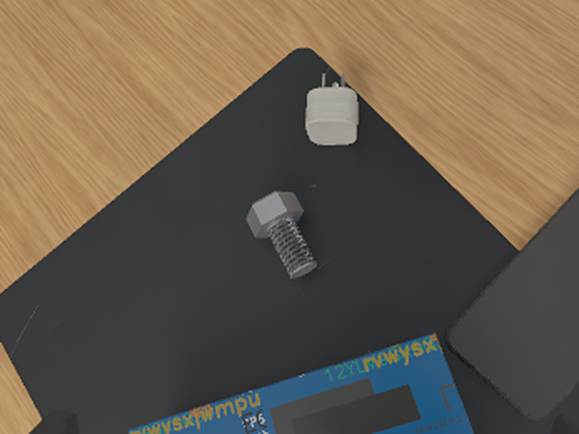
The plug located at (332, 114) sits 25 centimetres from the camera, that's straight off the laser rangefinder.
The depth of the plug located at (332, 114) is 25 centimetres.
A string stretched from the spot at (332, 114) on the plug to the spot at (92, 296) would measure 16 centimetres.
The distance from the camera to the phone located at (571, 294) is 23 centimetres.
